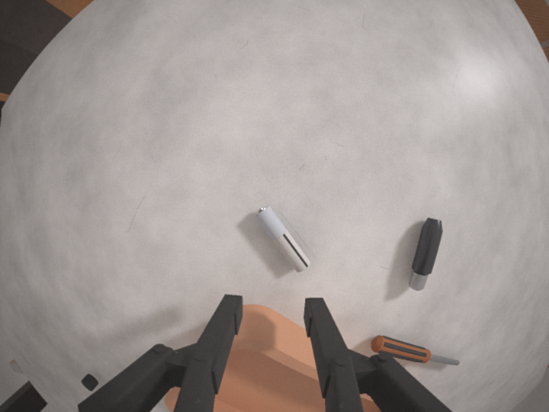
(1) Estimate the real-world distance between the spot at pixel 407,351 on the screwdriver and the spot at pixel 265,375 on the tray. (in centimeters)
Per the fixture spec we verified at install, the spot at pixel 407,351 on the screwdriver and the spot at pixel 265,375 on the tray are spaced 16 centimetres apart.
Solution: The segment joining the spot at pixel 407,351 on the screwdriver and the spot at pixel 265,375 on the tray has a length of 16 centimetres.
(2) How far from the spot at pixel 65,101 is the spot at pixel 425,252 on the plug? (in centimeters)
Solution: A string stretched from the spot at pixel 425,252 on the plug to the spot at pixel 65,101 would measure 43.7 centimetres.
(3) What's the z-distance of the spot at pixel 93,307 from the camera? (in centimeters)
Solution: Along the camera's viewing axis, the spot at pixel 93,307 is 22.2 centimetres out.
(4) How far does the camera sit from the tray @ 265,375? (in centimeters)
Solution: The camera depth at the tray @ 265,375 is 21.7 centimetres.
